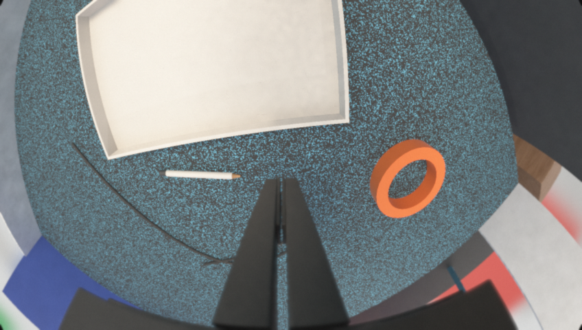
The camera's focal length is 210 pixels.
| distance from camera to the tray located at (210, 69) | 6.9 inches. |
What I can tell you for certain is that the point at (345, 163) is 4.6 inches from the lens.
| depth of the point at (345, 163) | 4.6 inches. |
